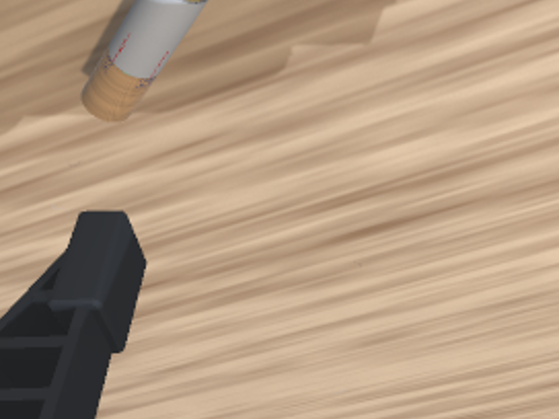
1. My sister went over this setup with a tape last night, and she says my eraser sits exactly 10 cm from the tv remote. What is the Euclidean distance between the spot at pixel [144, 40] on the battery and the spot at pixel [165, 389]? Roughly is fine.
about 22 cm
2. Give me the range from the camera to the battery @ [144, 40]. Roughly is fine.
about 20 cm
